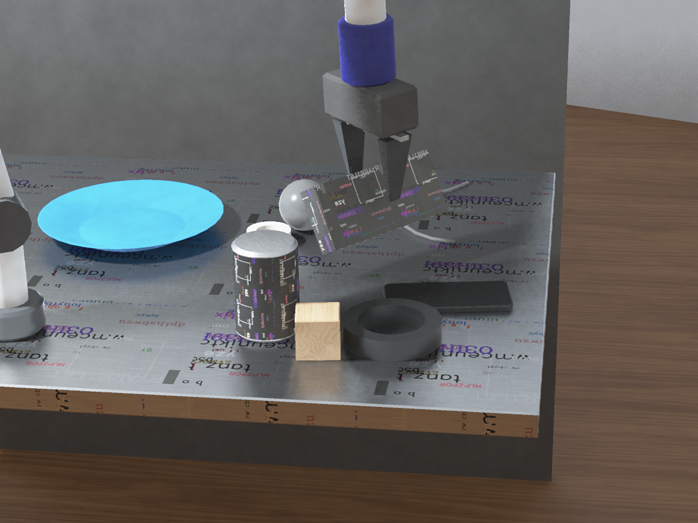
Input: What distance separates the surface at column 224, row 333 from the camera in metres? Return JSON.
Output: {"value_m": 1.83}
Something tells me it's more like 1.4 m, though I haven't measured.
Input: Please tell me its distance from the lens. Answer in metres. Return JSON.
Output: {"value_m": 1.83}
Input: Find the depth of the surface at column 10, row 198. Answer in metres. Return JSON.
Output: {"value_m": 1.78}
